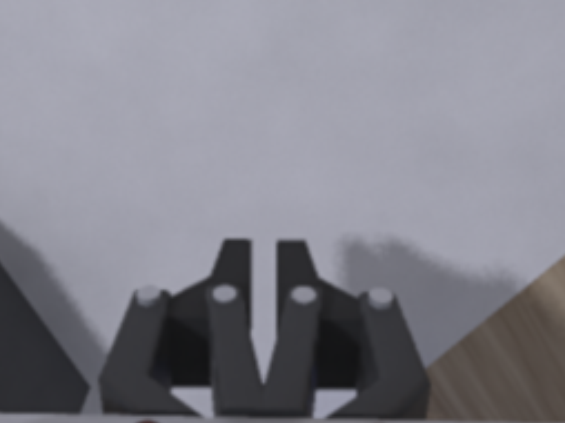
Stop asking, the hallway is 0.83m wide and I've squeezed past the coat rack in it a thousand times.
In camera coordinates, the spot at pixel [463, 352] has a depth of 0.22m.
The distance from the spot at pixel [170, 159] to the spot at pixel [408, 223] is 0.08m.
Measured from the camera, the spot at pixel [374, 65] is 0.17m away.
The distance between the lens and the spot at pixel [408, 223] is 0.2m.
